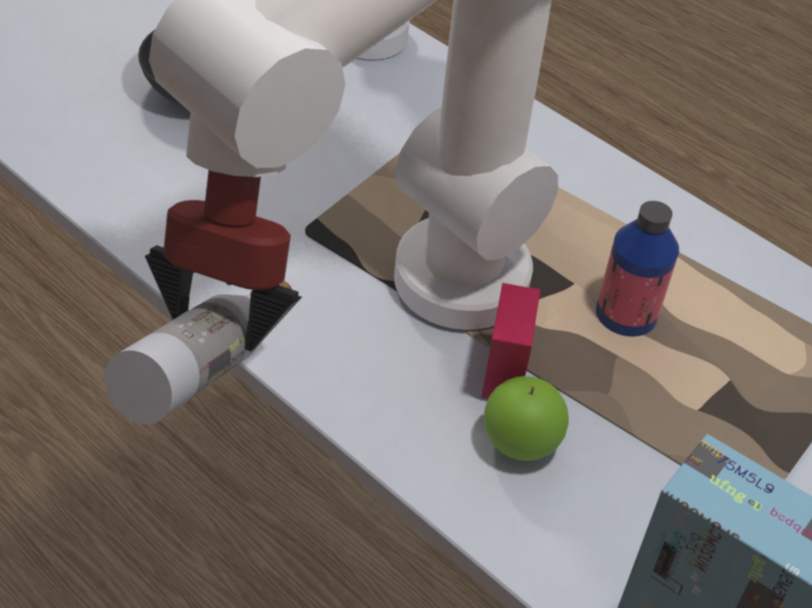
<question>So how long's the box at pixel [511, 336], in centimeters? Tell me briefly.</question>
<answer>Along its longest axis, the box at pixel [511, 336] measures 8.7 centimetres.</answer>
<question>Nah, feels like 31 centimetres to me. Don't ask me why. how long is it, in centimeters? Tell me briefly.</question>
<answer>The longest visible dimension of the box at pixel [511, 336] is 8.7 centimetres.</answer>
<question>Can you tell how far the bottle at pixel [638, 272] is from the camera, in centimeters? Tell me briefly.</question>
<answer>The camera is separated from the bottle at pixel [638, 272] by 120.2 centimetres.</answer>
